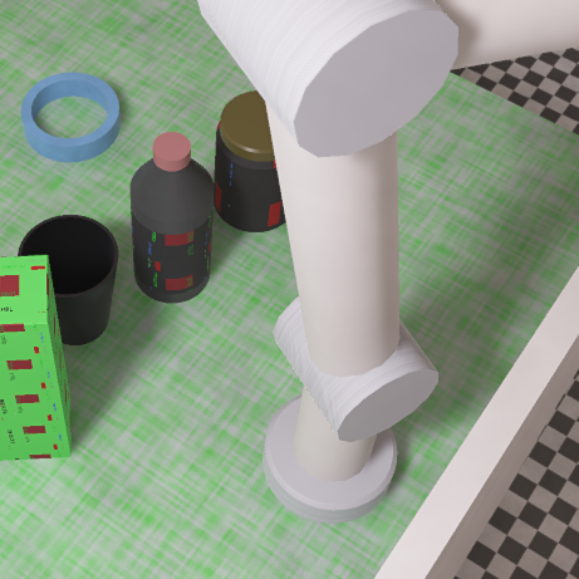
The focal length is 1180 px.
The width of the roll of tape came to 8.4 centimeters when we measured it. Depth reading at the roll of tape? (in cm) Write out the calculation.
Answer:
Real size = 8.4 cm (as stated)
Opposite edges: (21, 117), (118, 117)
Size in pixels = 118 − 21 = 97 px
Depth = focal length × real size / size in pixels = 1180 × 8.4 / 97 = 102.2 cm
